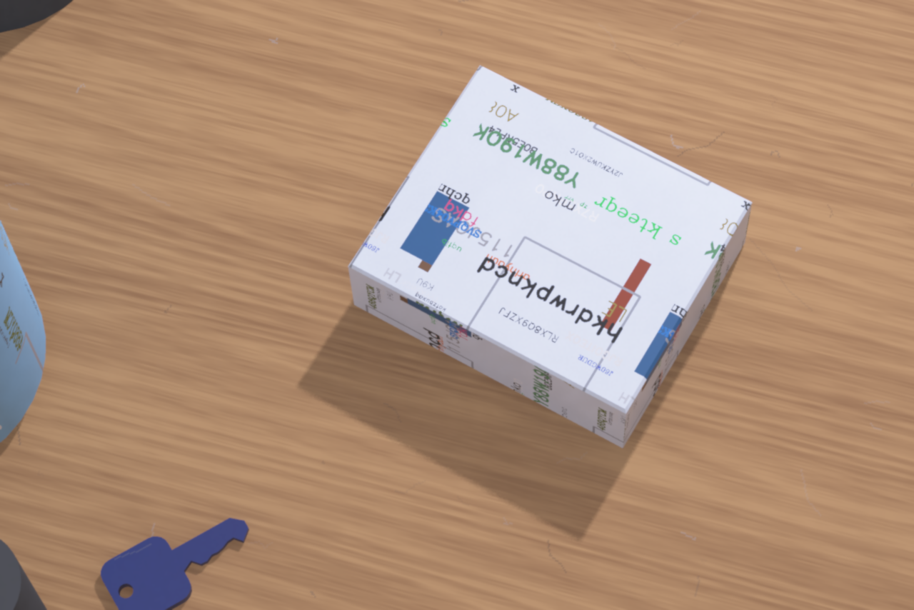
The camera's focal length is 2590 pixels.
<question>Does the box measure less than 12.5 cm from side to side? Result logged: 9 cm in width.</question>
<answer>yes</answer>
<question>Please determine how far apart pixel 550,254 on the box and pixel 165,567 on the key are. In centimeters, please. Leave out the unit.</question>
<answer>13.5</answer>
